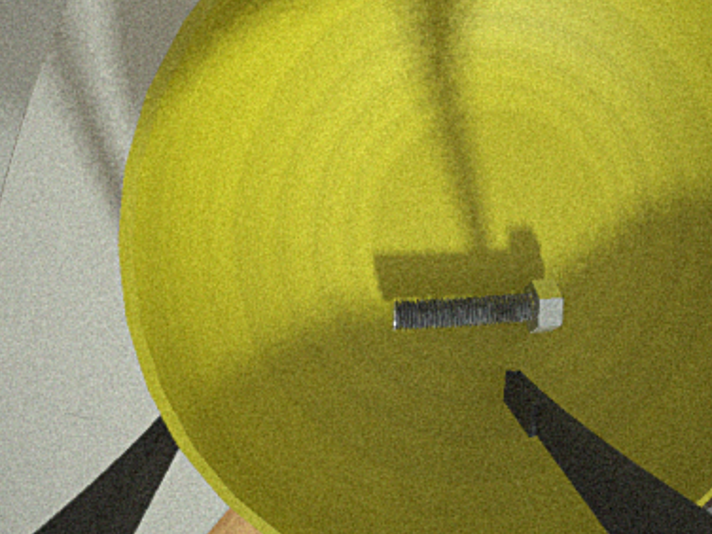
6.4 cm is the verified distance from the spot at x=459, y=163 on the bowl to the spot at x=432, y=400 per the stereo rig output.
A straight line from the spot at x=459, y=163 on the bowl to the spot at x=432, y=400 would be 6.4 cm long.
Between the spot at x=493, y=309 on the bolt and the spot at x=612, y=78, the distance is 6.9 cm.
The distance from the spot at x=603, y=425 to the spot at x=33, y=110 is 18.8 cm.
